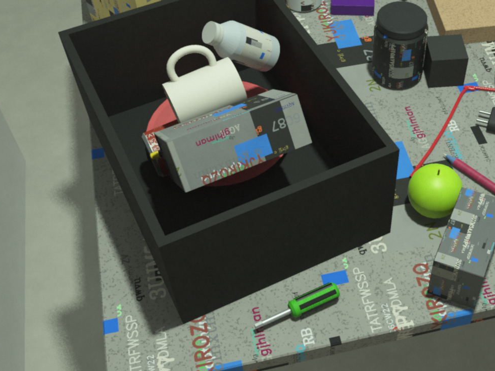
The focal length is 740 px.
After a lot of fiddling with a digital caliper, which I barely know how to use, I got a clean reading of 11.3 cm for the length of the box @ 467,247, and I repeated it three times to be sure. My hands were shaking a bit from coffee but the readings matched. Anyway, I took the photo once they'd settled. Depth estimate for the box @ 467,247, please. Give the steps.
True size ≈ 11.3 cm (your figure)
Endpoints: (449, 300), (483, 194)
Size in pixels = √((483 − 449)² + (300 − 194)²) = 111 px
Depth = focal length × true size / size in pixels = 740 × 11.3 / 111 = 75.3 cm
